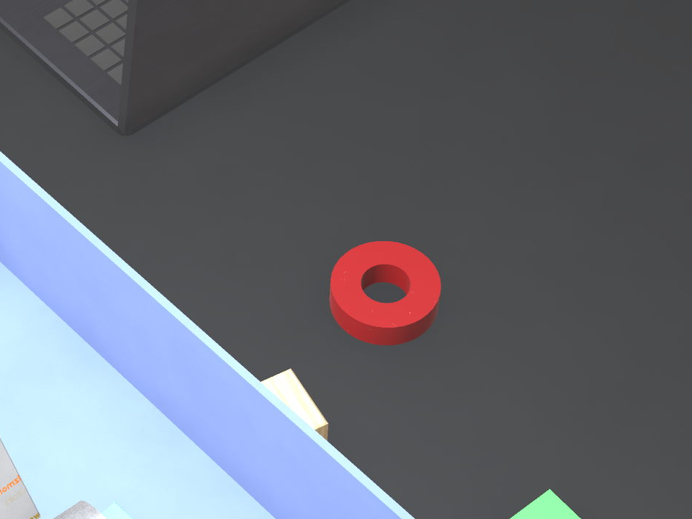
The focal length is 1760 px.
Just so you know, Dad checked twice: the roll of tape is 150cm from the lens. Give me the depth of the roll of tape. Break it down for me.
Depth: about 150.0 cm, as given
Answer: 150.0 cm
